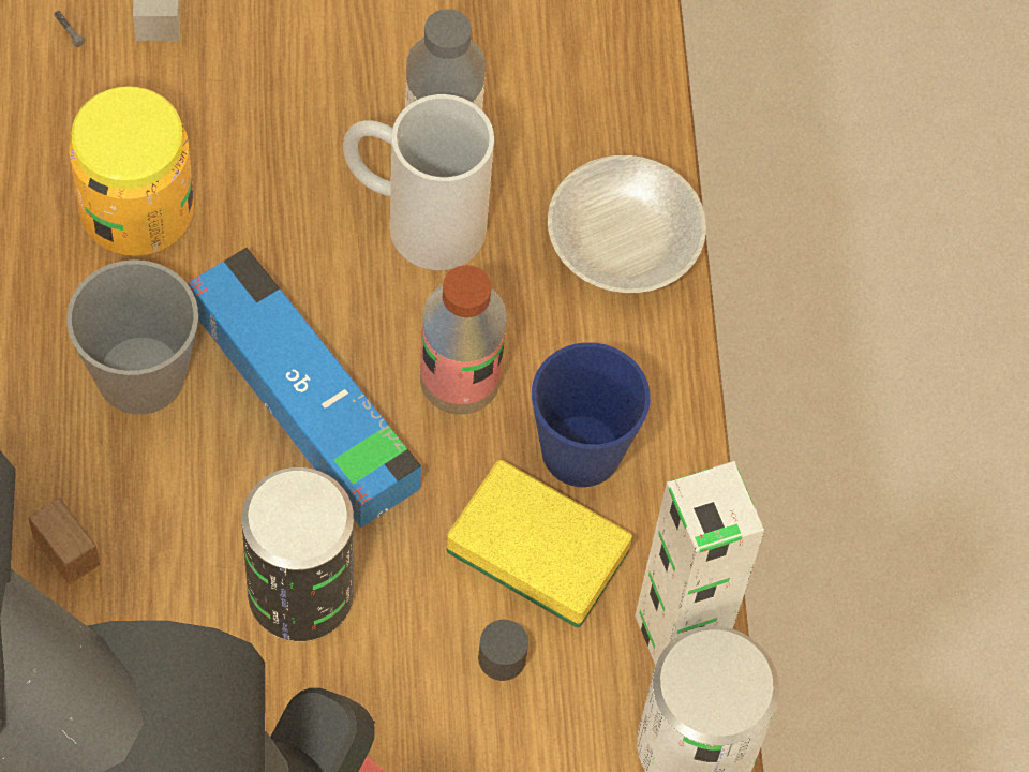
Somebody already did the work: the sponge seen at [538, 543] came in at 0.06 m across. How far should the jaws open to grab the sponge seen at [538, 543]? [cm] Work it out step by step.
Real size = 6.0 cm (from the question)
There's nothing to calculate: the width is 6.0 cm.
